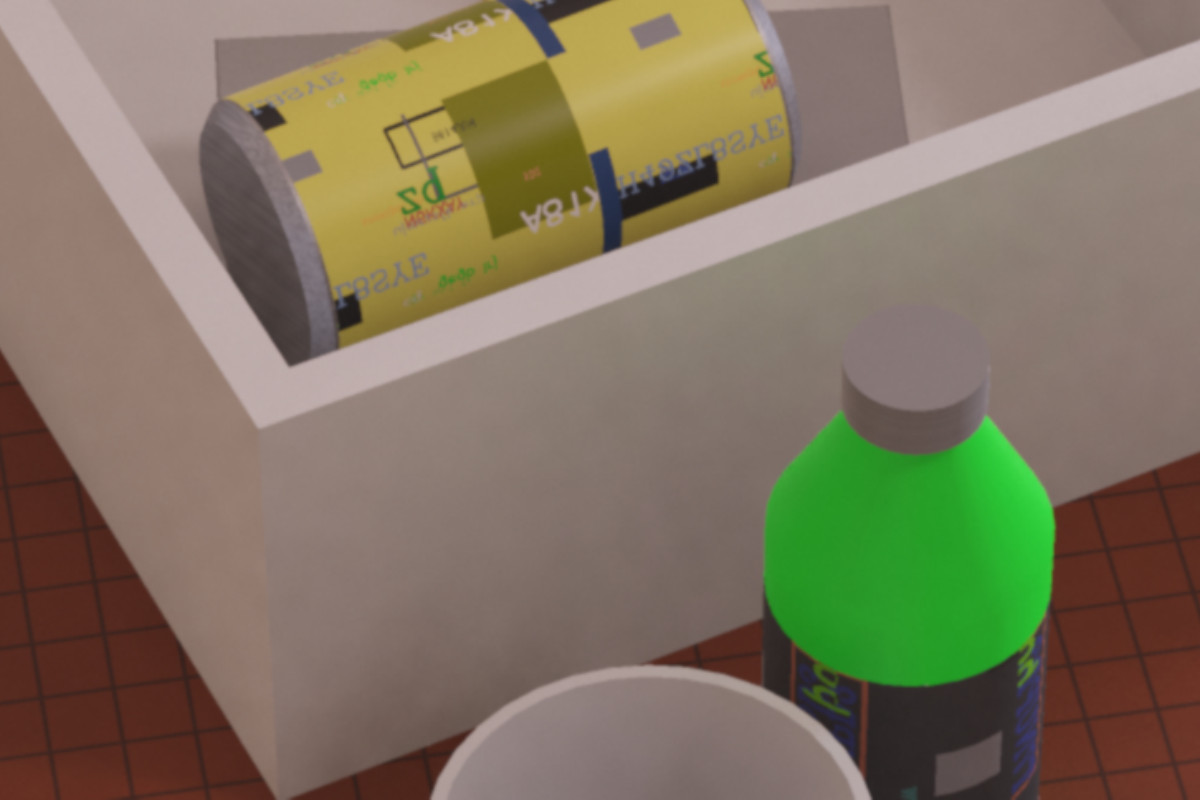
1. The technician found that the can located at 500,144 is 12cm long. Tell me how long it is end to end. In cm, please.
12cm.
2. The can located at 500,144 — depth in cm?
Depth: 142cm.
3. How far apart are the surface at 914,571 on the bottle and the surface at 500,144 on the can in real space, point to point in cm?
It comes to 15cm.
